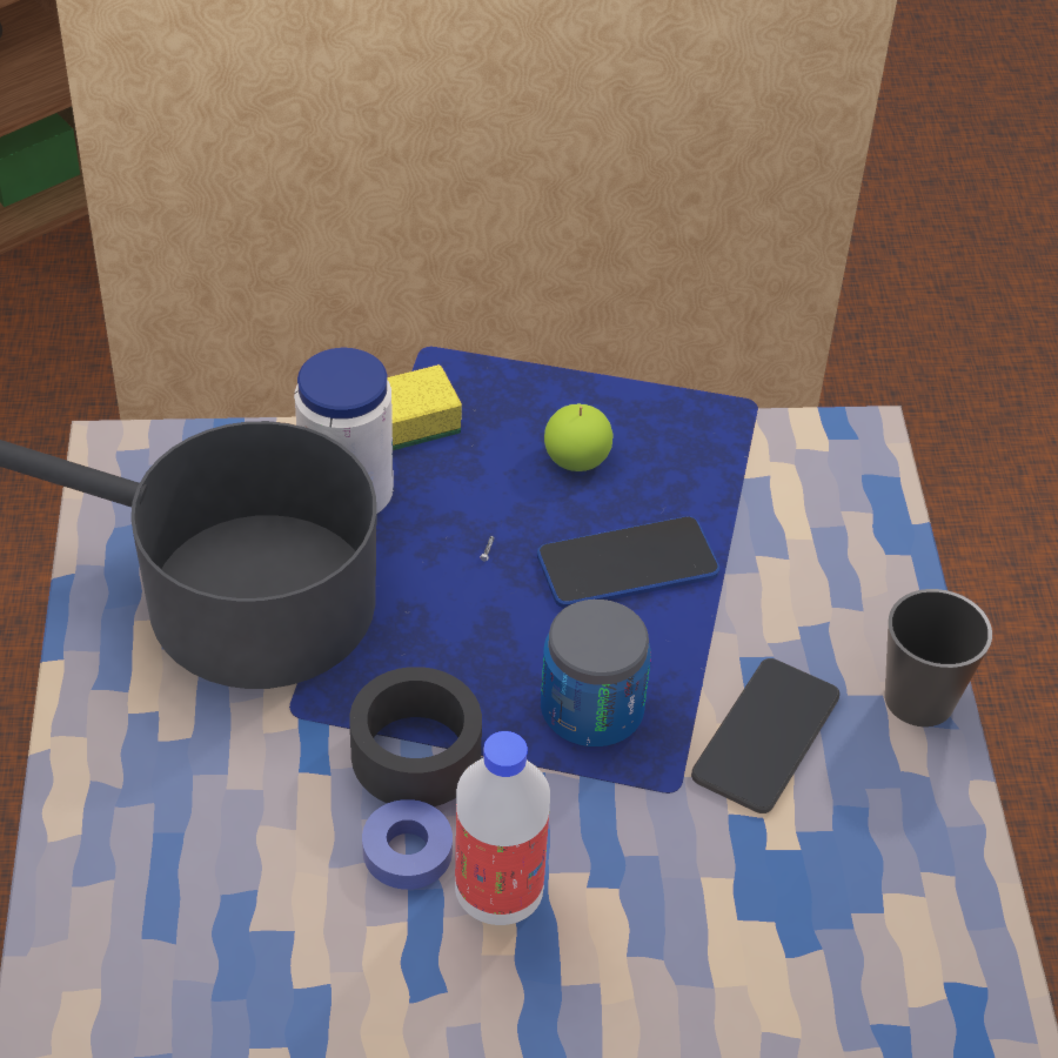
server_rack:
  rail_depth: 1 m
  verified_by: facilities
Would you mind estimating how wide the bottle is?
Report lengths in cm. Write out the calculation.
Depth ~ 148.2 cm
Opposite edges: (457, 827), (547, 829)
Span in pixels = sqrt((547 - 457)**2 + (829 - 827)**2) = 90 px
Focal length ~ 2080 px
Real span = depth * span in pixels / focal length = 148.2 * 90 / 2080 = 6.4 cm
